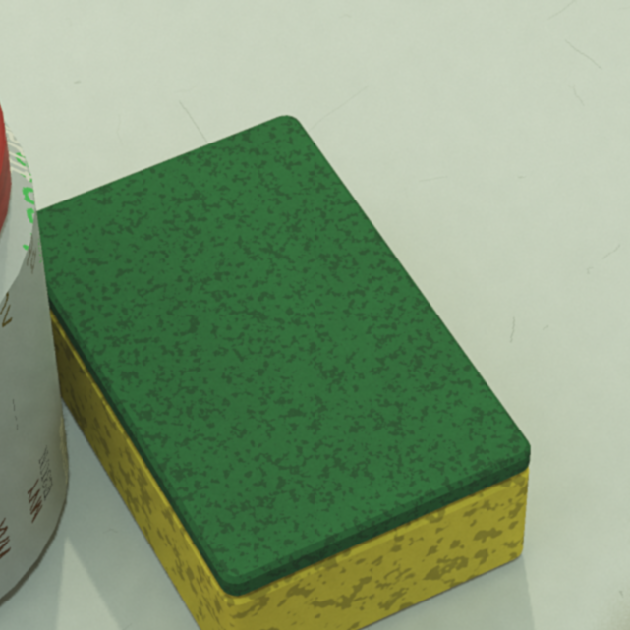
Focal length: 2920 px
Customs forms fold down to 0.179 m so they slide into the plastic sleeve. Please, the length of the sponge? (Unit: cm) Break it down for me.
Depth ~ 58.3 cm
Opposite edges: (145, 169), (407, 607)
Size in the image = sqrt((407 - 145)**2 + (607 - 169)**2) = 510 px
Actual size = depth * size in the image / focal length = 58.3 * 510 / 2920 = 10.2 cm
